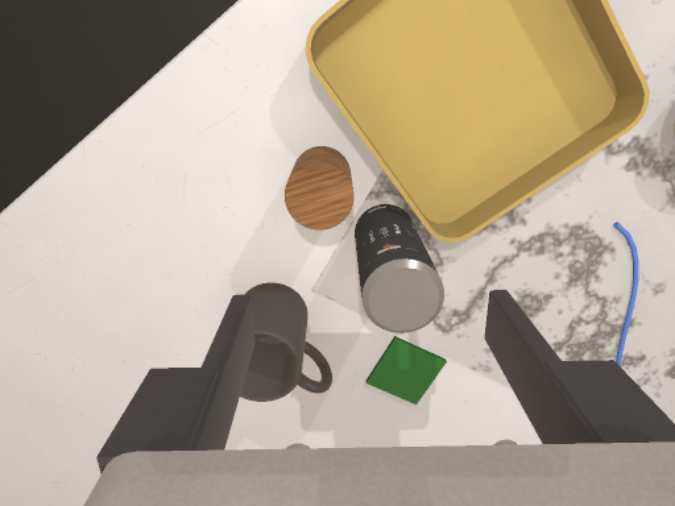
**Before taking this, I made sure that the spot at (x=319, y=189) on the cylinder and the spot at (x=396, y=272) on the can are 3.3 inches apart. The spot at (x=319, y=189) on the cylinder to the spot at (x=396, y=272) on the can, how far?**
3.3 inches

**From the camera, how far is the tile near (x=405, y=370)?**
~17.9 inches

